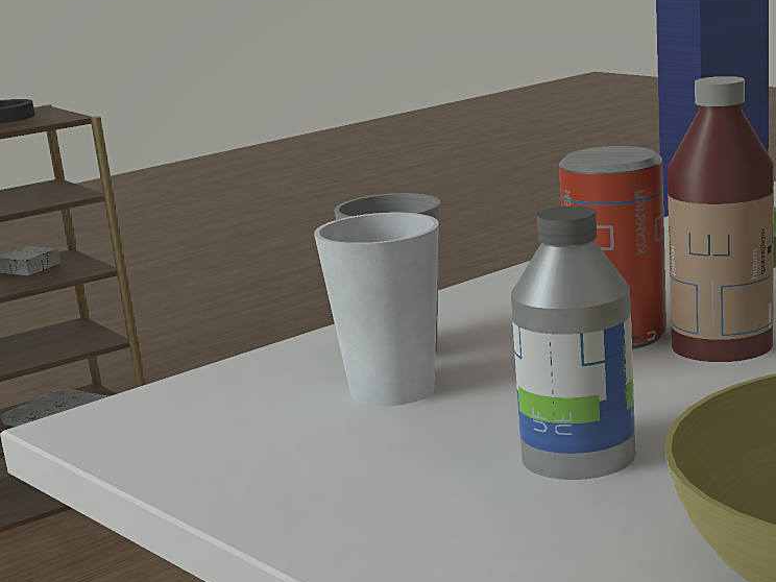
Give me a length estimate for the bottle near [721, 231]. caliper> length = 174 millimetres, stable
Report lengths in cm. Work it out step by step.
Physical span = 17.4 cm (your figure)
So the length is 17.4 cm.
